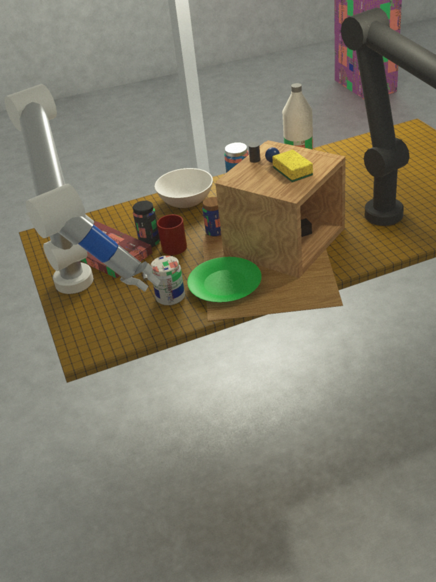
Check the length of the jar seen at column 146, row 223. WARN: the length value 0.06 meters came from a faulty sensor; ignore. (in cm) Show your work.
Depth ~ 200.3 cm
Edge pixels: (141, 200), (150, 244)
Size in the image = sqrt((150 - 141)**2 + (244 - 200)**2) = 45 px
Focal length ~ 710 px
Physical size = depth * size in the image / focal length = 200.3 * 45 / 710 = 12.7 cm
